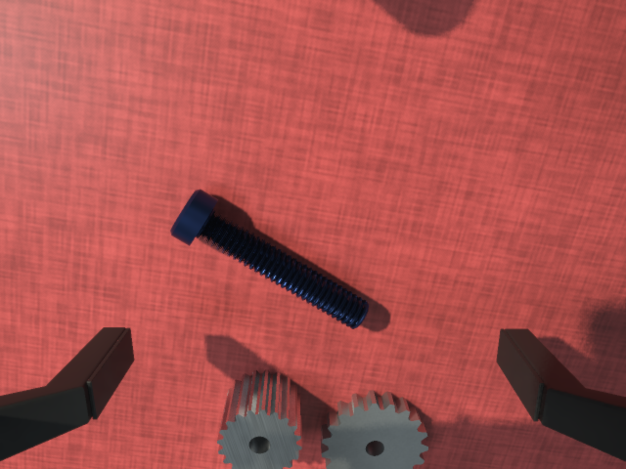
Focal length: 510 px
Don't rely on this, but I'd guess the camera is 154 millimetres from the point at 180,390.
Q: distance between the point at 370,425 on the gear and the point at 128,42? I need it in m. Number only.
0.138
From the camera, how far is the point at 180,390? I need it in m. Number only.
0.171
